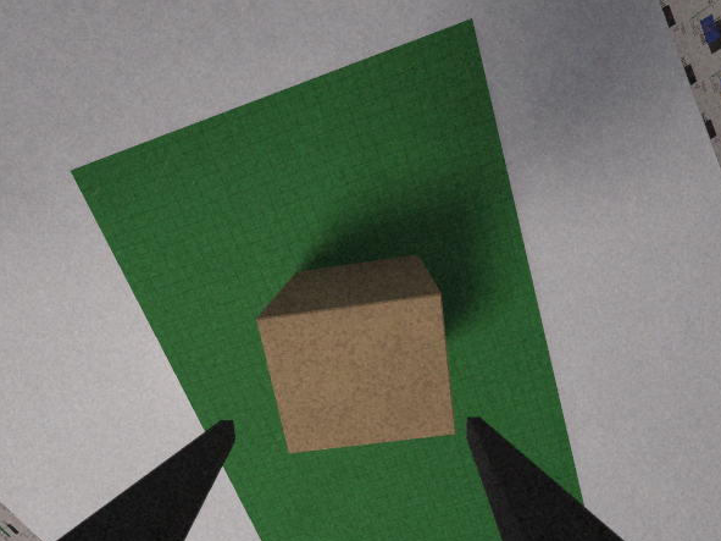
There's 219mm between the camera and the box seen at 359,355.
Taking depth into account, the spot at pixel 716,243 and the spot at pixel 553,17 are 240mm apart.
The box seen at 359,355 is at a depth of 219mm.
